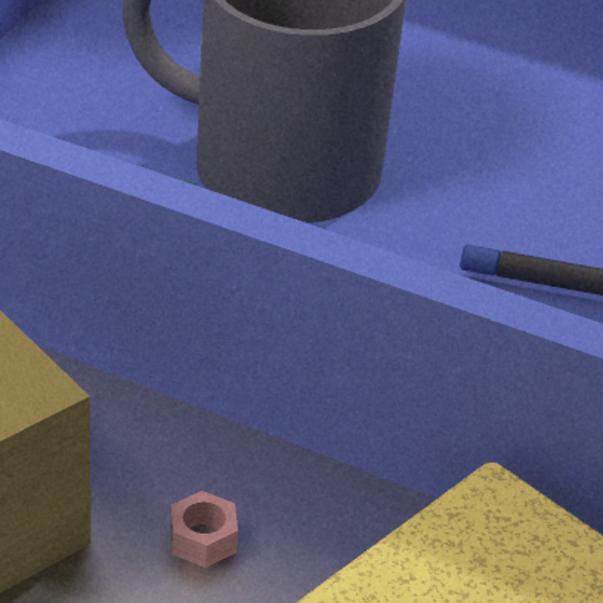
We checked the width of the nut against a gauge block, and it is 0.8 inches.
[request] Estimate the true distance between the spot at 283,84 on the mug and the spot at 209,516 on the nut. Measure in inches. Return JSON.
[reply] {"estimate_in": 6.3}
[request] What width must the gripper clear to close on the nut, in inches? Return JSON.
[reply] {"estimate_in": 0.8}
